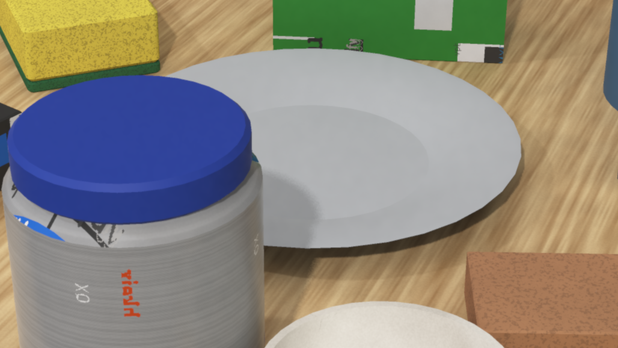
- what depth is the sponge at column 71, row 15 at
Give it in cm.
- 74.1 cm.
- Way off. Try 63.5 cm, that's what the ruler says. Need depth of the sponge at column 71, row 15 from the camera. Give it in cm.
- The depth is 63.5 cm.
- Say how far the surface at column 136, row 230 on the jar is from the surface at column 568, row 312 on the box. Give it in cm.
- I get 15.3 cm.
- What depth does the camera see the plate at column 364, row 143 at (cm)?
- 59.1 cm.
